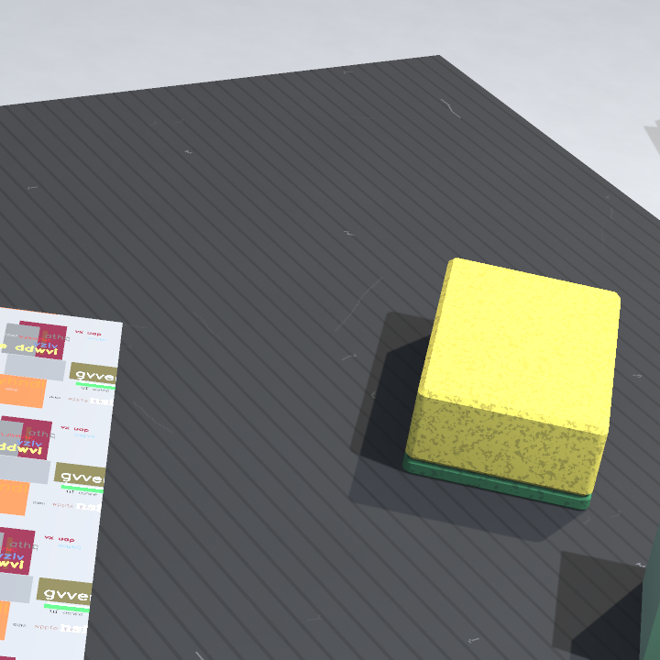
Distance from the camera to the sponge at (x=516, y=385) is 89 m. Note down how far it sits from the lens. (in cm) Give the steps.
89 m can't be right, so I'll go by the picture.
Physical size: about 7.3 cm
Edge pixels: (424, 363), (611, 403)
Size in pixels = sqrt((611 - 424)^2 + (403 - 363)^2) = 191 px
Focal length: about 2330 px
Distance = focal length * physical size / size in pixels = 2330 * 7.3 / 191 = 89.1 cm
